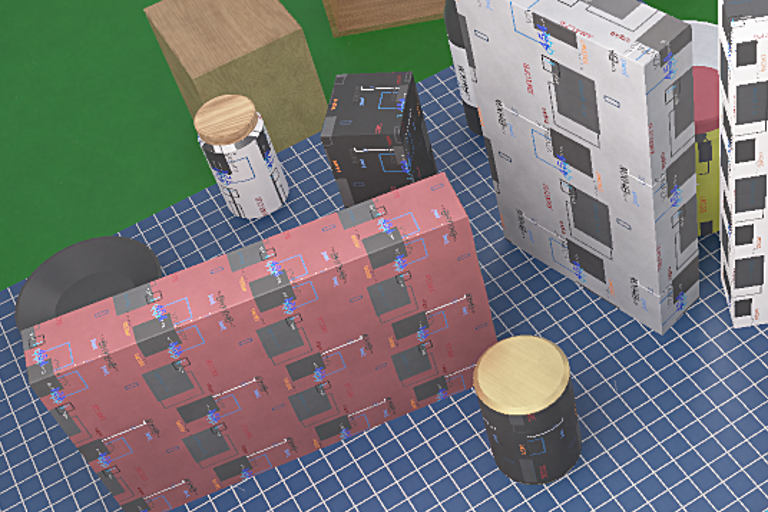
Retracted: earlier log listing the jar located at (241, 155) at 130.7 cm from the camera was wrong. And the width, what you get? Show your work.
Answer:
Distance from the camera ≈ 117.5 cm
Edge pixels: (211, 168), (271, 144)
Span in pixels = √((271 - 211)² + (168 - 144)²) = 65 px
Focal length ≈ 1230 px
Actual span = distance from the camera · span in pixels / focal length = 117.5 · 65 / 1230 = 6.2 cm
